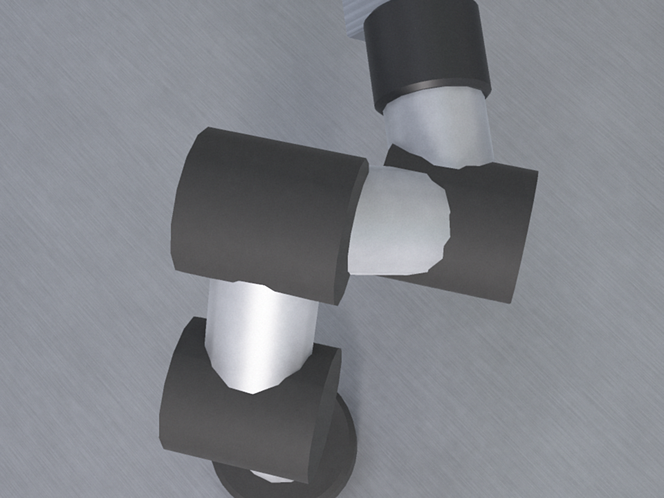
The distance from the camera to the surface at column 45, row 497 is 783 mm.
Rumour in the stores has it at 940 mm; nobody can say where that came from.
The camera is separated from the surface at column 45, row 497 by 783 mm.
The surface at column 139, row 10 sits 902 mm from the camera.
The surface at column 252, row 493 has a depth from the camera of 740 mm.
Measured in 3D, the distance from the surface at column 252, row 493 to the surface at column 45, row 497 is 155 mm.
